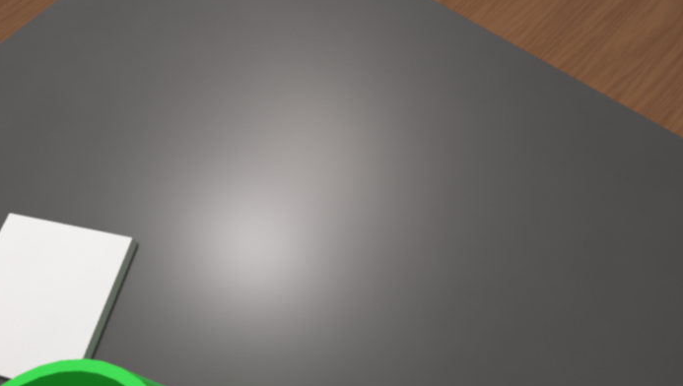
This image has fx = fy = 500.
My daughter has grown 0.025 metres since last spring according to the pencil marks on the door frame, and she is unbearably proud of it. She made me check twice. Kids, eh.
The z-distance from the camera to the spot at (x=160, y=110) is 0.299 metres.
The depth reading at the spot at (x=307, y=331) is 0.234 metres.
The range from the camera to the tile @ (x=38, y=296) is 0.251 metres.
